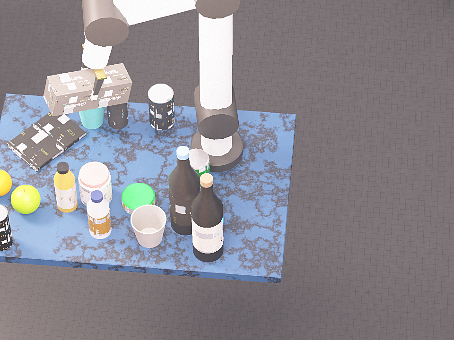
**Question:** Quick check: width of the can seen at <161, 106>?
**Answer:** 0.06 m

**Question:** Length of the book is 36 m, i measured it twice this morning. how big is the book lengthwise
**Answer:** It looks closer to 0.17 m, so I'd double-check that 36 m.

